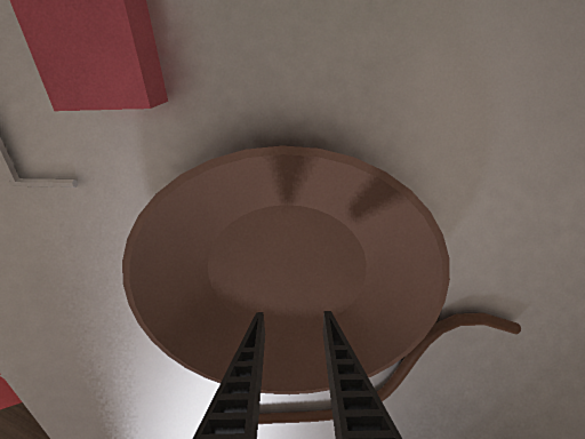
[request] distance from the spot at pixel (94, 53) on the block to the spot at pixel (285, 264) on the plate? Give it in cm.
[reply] about 11 centimeters
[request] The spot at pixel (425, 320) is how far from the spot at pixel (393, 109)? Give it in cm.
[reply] about 9.9 centimeters
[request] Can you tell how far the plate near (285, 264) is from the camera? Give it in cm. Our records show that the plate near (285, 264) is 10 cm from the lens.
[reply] 10 centimeters
